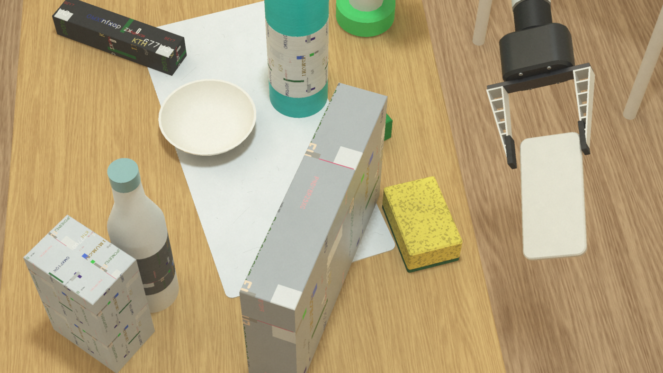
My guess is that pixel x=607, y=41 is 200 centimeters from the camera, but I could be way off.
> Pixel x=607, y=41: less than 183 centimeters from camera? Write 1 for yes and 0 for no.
0
